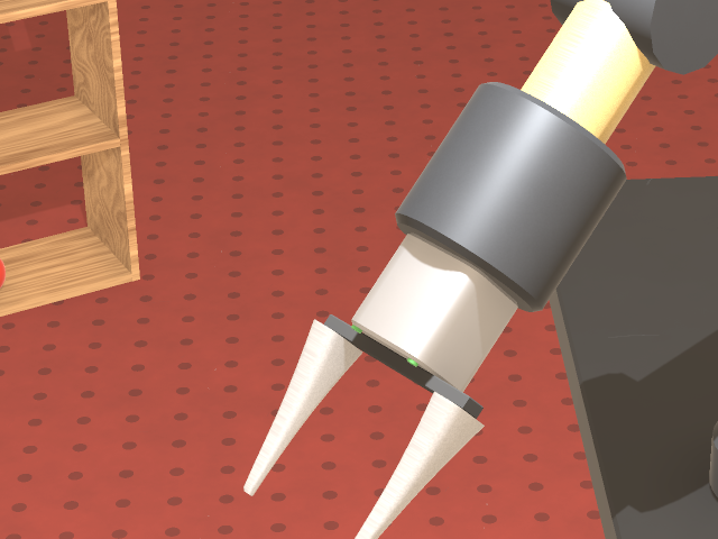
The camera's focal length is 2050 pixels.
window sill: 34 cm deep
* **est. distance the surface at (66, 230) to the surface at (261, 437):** 59.5 cm
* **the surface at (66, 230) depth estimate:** 281.1 cm
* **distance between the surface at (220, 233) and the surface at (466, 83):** 60.1 cm
